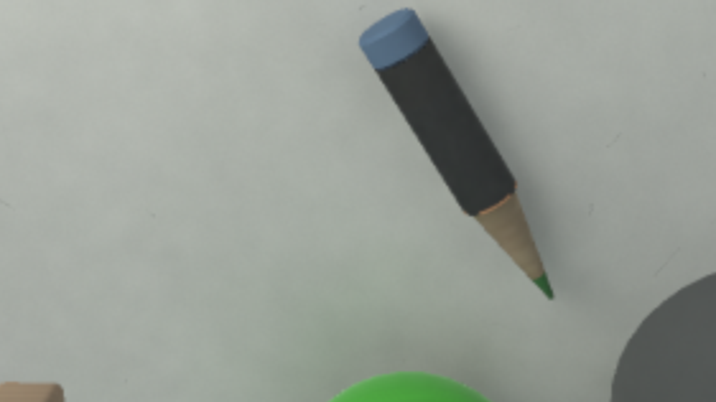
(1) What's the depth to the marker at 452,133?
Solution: 20.4 centimetres
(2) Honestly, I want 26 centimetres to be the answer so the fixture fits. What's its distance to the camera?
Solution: 20.4 centimetres
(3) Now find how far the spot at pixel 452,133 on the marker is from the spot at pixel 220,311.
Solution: 8.3 centimetres
